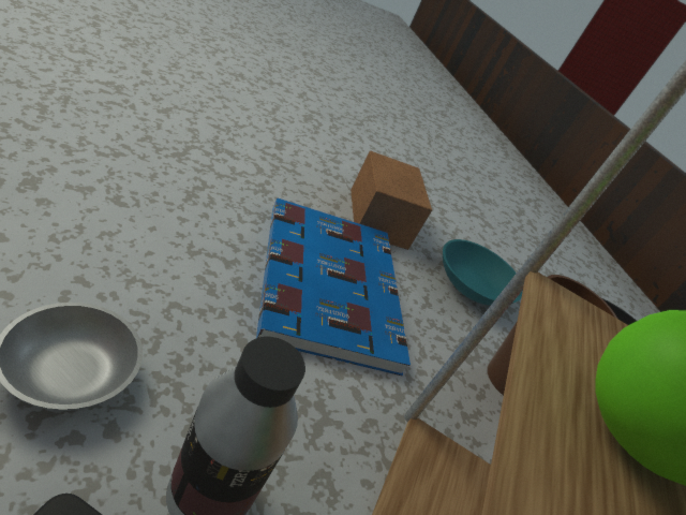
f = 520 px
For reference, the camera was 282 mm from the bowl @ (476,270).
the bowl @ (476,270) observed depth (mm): 282
